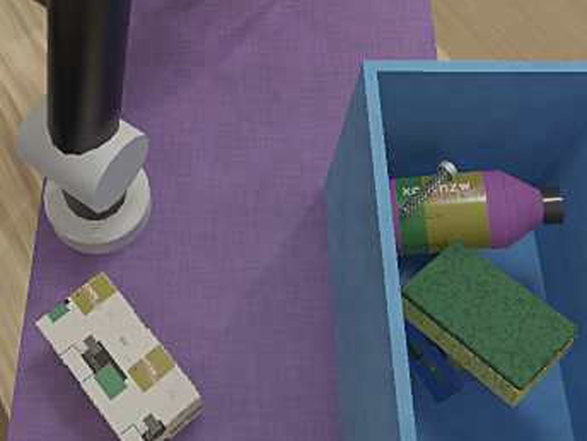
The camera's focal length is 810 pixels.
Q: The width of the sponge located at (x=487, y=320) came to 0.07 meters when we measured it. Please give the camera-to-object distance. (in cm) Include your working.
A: Real size = 7.0 cm (given)
Endpoints: (454, 356), (515, 282)
Size in the image = √((515 − 454)² + (356 − 282)²) = 96 px
Distance from the camera = focal length × real size ÷ size in the image = 810 × 7.0 ÷ 96 = 59.1 cm
